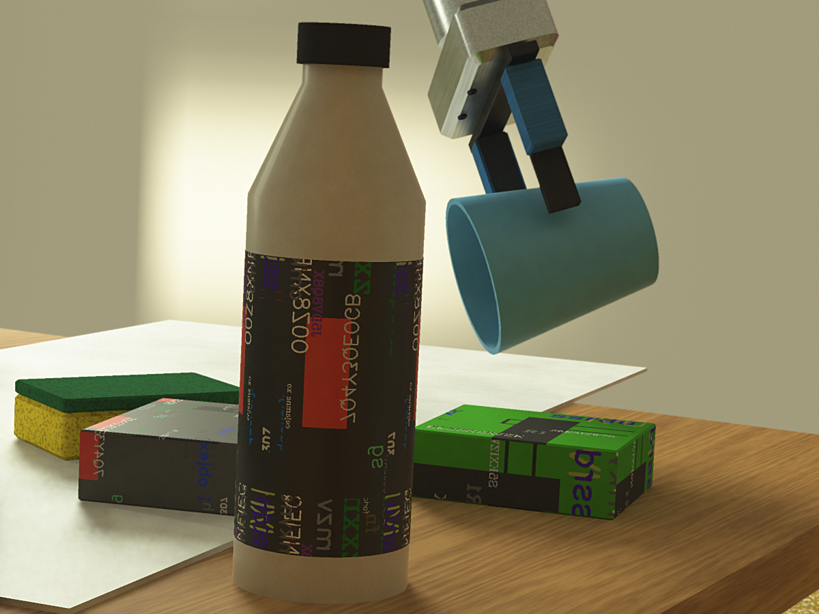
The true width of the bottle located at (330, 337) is 57 millimeters.
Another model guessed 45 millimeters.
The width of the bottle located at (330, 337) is 57 millimeters.
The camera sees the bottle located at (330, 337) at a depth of 593 millimeters.
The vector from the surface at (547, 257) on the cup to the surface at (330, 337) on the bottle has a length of 328 millimeters.
